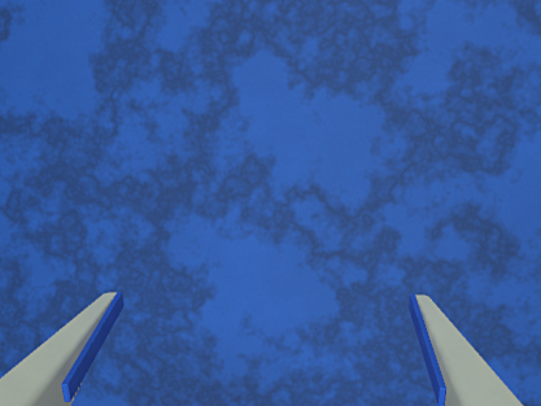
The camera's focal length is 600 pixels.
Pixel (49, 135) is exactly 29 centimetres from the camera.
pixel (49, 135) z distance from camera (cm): 29
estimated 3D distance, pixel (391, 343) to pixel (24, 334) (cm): 17.7
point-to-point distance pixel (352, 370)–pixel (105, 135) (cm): 15.9
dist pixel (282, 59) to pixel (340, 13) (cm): 3.3
